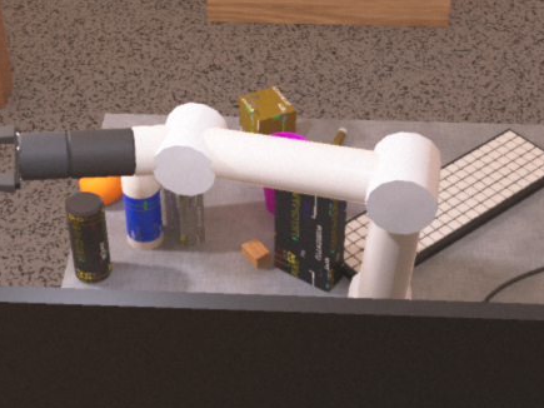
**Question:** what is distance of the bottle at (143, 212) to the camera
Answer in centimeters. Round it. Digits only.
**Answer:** 173

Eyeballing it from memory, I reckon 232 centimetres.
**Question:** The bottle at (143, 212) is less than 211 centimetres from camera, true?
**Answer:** Yes.

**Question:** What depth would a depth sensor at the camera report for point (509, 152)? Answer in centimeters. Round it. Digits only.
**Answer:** 193

